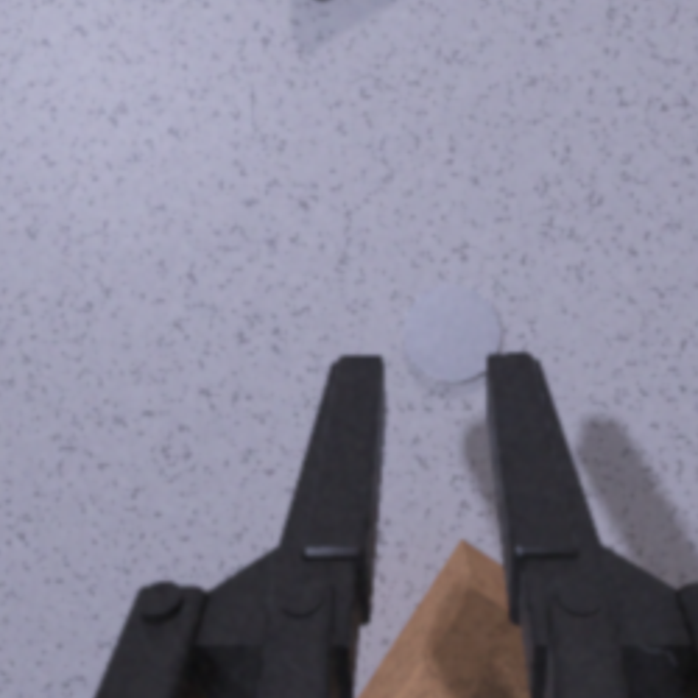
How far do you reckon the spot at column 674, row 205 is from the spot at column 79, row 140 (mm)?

144 millimeters

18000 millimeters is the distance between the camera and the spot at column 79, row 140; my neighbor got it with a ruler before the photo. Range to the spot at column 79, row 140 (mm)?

It looks closer to 190 millimeters, so I'd double-check that 18000 millimeters.

